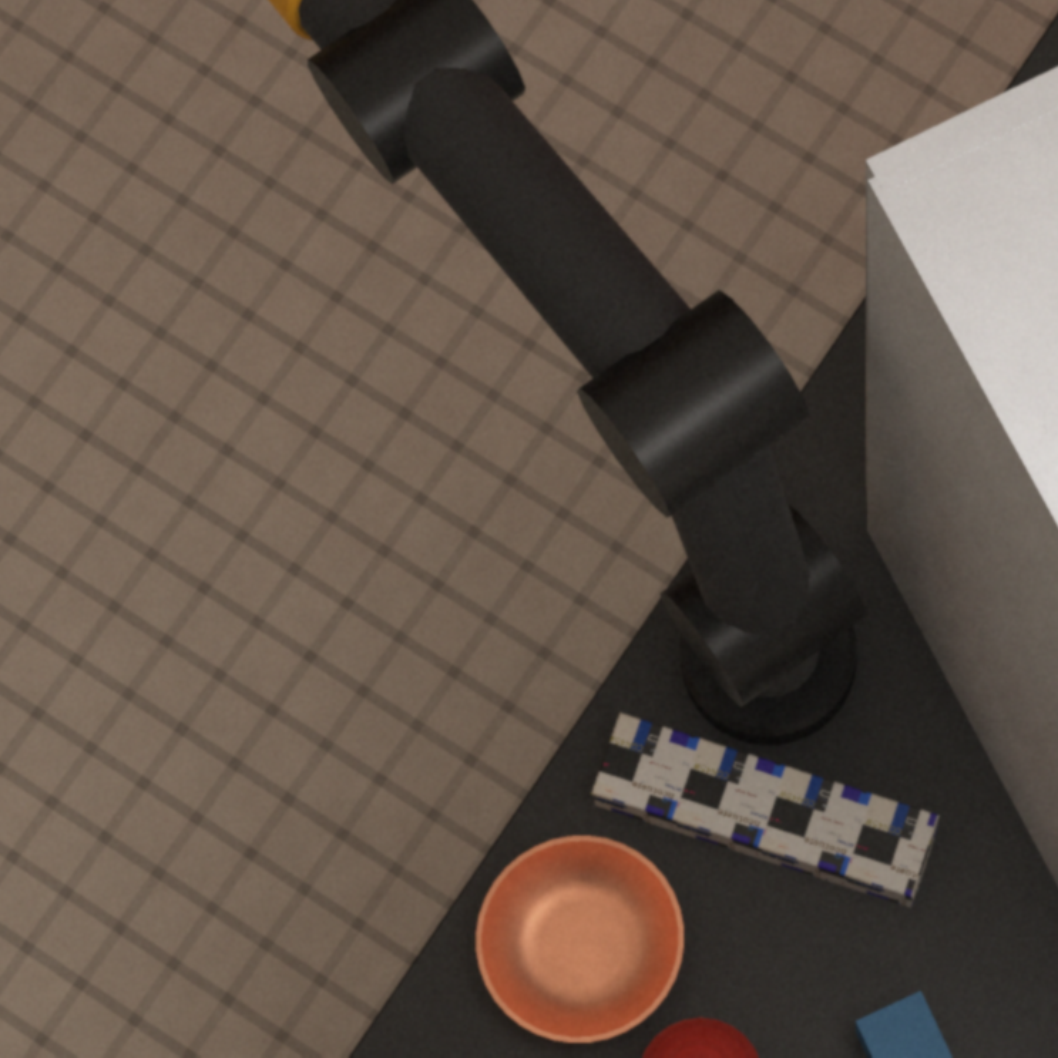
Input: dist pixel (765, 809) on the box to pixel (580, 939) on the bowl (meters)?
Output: 0.13 meters
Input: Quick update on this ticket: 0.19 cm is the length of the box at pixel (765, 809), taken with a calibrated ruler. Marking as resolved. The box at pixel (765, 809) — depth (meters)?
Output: 2.21 meters
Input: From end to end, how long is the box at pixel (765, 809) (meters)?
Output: I think there's been a mix-up: it looks like 0.19 meters, not 0.19 cm.
